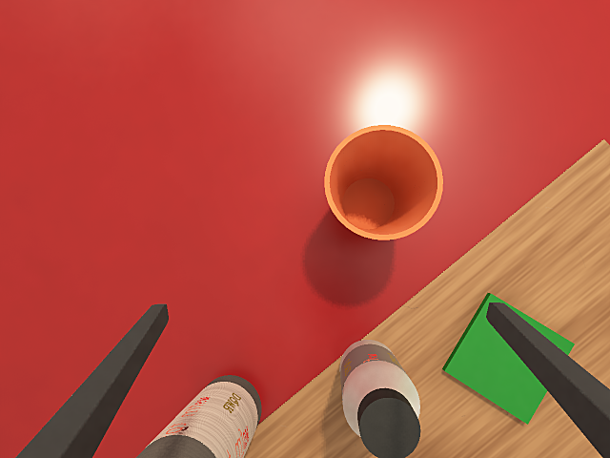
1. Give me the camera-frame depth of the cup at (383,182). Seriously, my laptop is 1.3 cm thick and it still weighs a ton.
Approx. 27.3 cm.
